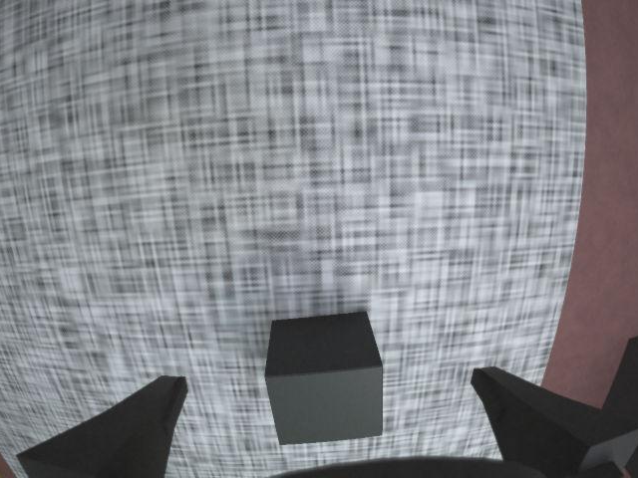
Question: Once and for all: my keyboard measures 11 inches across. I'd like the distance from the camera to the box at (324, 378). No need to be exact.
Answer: 8 inches

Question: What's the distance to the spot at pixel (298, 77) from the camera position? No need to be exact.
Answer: 8 inches

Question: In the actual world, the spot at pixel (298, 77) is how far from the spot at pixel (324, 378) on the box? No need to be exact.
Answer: 7 inches

